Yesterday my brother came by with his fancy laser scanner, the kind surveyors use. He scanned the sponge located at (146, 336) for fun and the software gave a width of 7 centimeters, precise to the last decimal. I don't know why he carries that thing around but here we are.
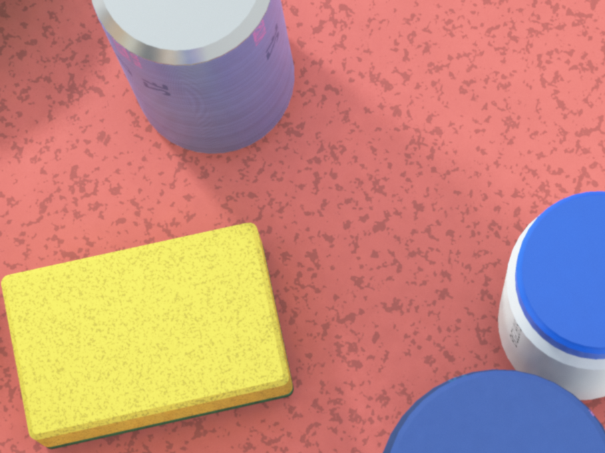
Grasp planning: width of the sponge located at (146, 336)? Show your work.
Physical size = 7.0 cm, as given
There's nothing to calculate: the width is 7.0 cm.
